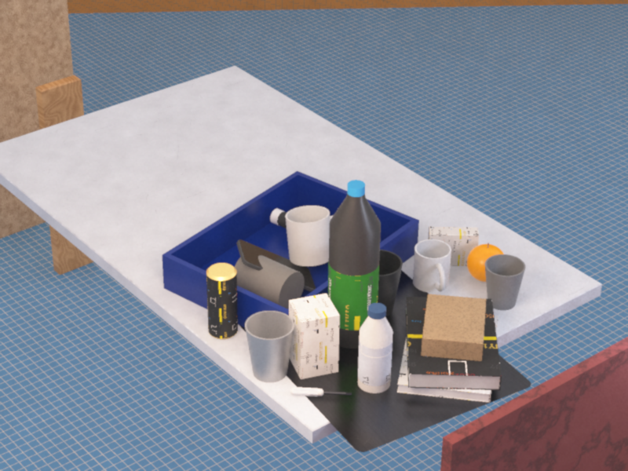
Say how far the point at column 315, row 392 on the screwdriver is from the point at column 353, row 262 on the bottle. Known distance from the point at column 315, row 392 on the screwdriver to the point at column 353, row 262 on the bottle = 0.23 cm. About 0.23 m, going by the photo. Is 0.23 cm a typo?
